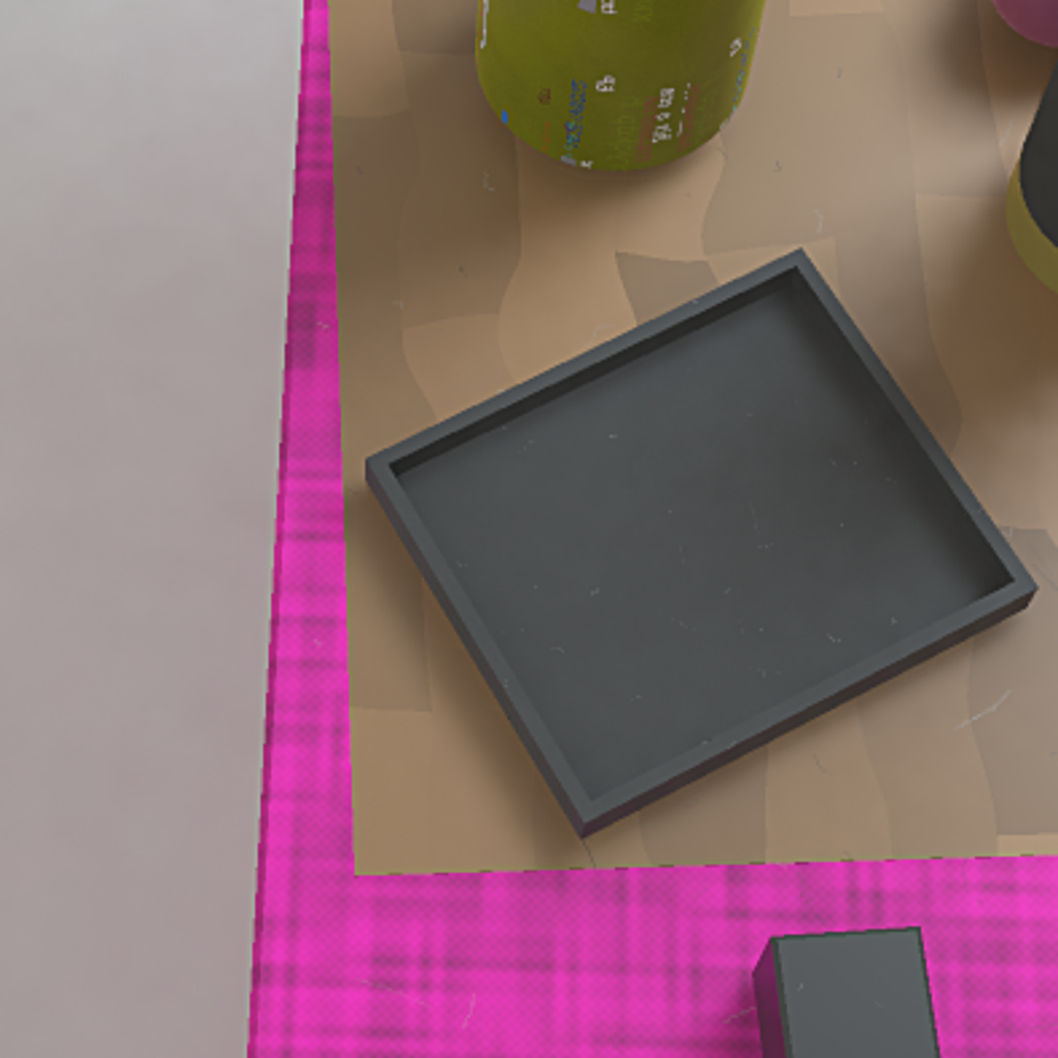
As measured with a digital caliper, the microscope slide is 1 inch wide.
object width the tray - 5 inches
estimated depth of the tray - 23 inches
